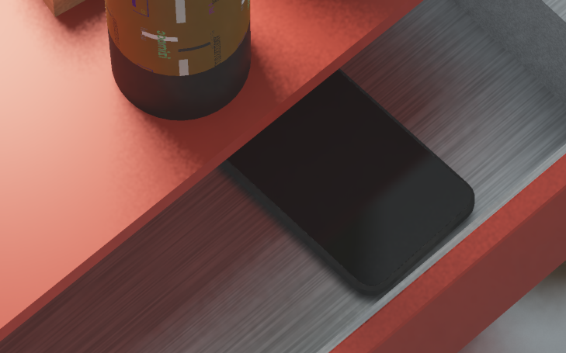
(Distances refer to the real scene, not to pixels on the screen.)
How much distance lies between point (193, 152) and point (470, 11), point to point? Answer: 0.2 m
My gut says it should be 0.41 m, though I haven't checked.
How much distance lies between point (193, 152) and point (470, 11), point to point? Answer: 0.2 m
